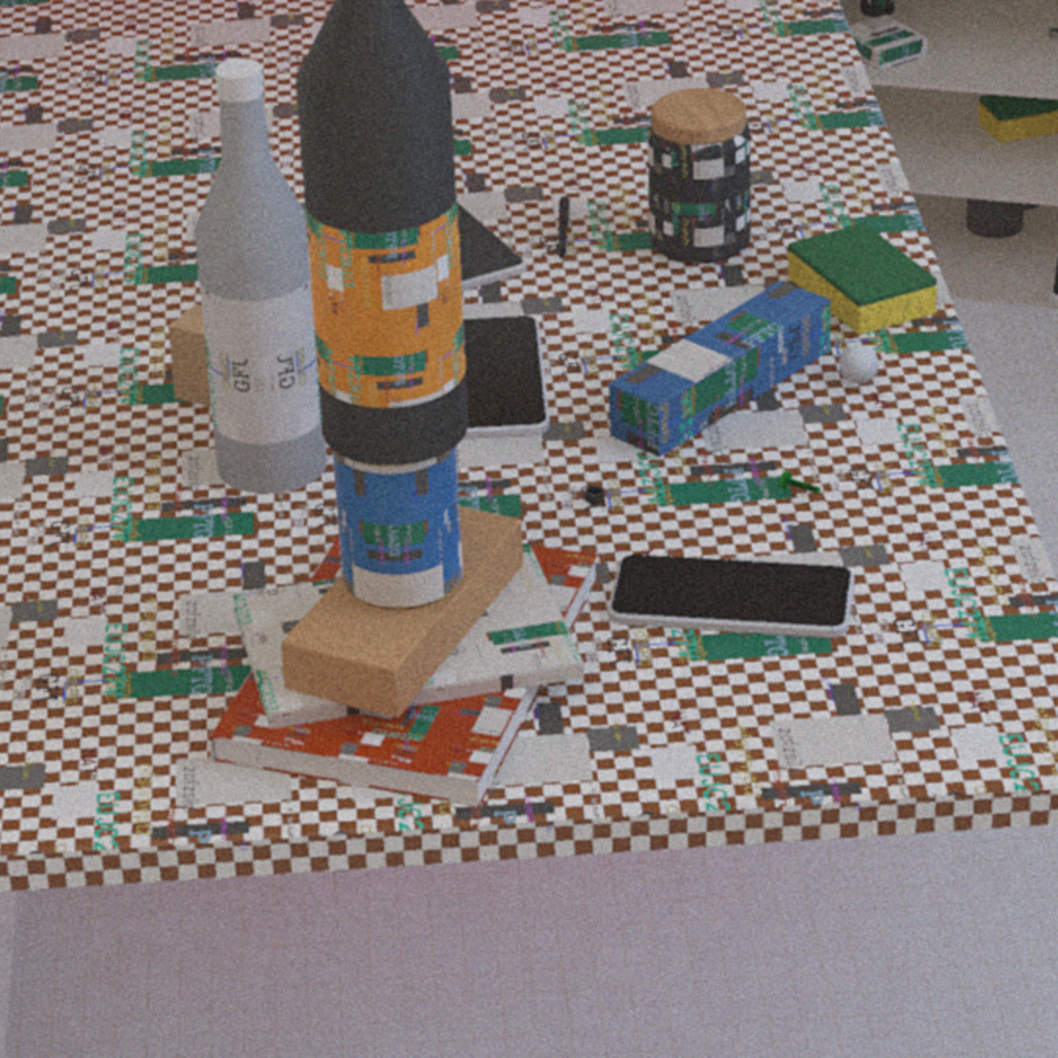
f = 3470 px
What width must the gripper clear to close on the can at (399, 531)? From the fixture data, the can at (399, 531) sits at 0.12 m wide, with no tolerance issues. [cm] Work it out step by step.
True span = 12.0 cm (as stated)
Answer: 12.0 cm
